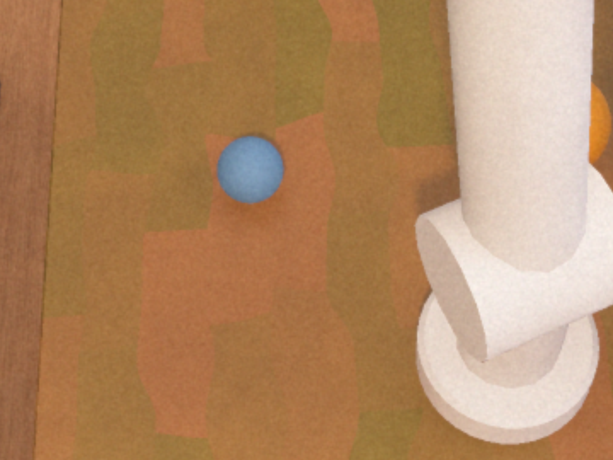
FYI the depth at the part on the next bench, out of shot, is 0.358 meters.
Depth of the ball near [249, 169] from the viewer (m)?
0.86
